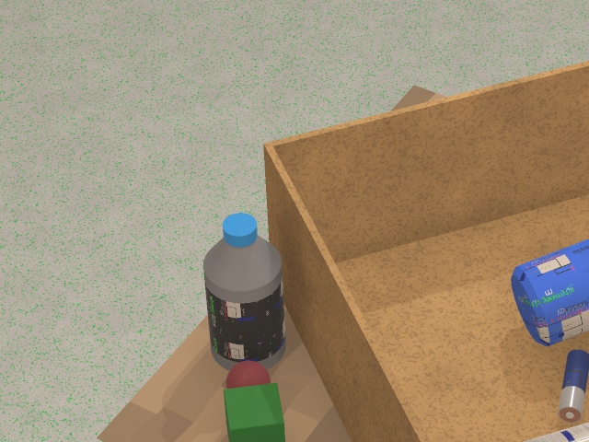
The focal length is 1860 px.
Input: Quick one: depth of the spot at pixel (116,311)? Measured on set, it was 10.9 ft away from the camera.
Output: 10.9 ft
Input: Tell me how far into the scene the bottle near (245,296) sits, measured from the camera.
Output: 6.4 ft
